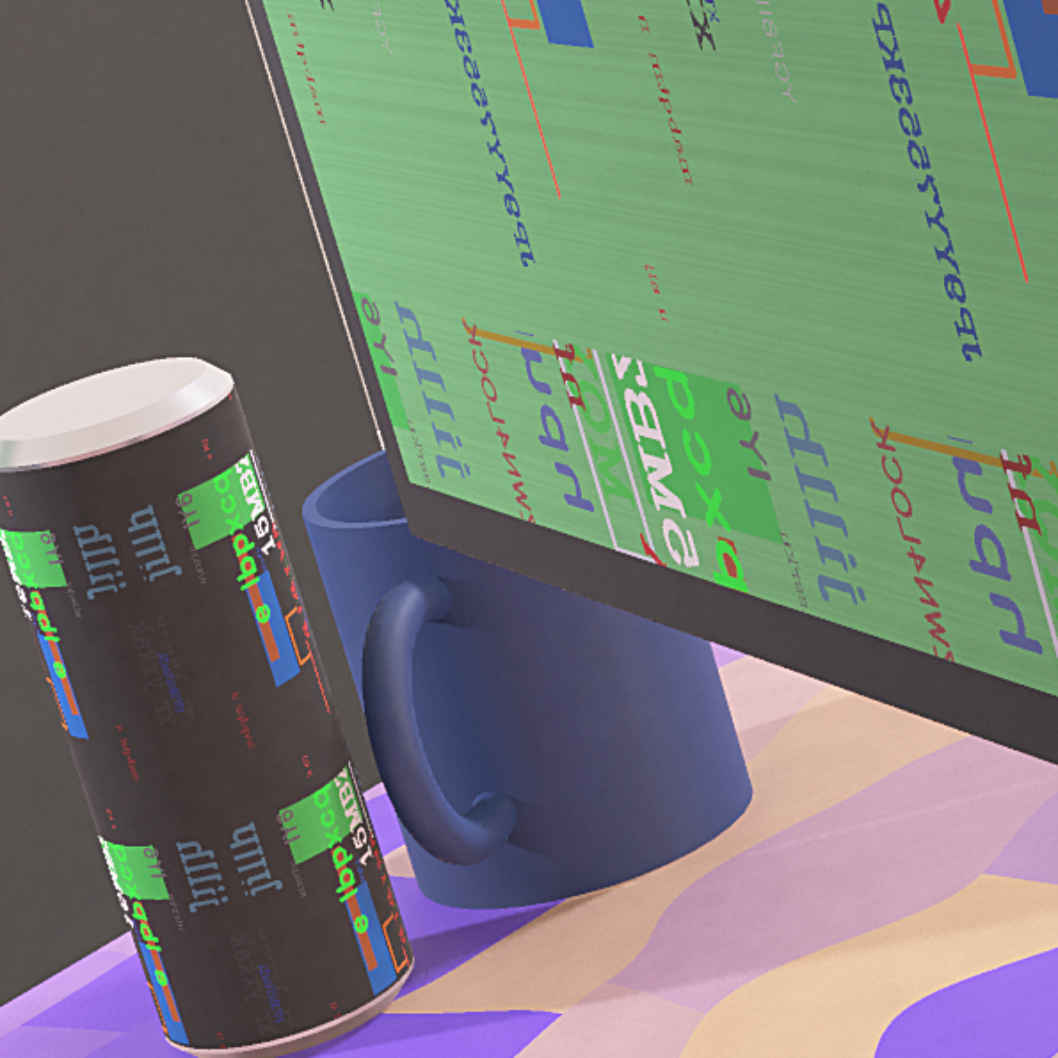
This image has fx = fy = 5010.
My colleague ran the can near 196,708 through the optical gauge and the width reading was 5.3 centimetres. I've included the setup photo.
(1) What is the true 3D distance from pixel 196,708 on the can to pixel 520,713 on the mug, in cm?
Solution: 8.3
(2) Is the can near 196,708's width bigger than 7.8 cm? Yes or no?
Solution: No.
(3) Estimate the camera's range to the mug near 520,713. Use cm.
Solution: 103.2
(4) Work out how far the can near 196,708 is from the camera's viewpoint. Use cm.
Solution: 98
